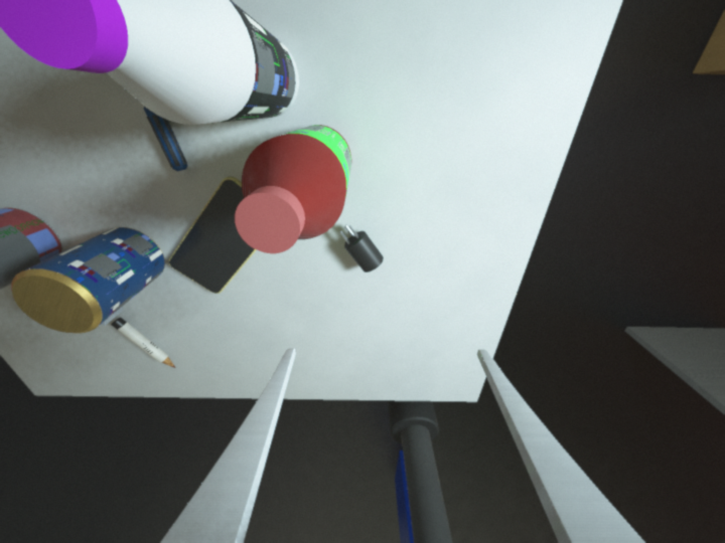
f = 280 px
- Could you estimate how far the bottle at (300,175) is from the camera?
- The camera is 152 millimetres from the bottle at (300,175).
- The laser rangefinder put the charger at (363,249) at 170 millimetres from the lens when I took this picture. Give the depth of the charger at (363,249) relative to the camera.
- The depth is 170 millimetres.
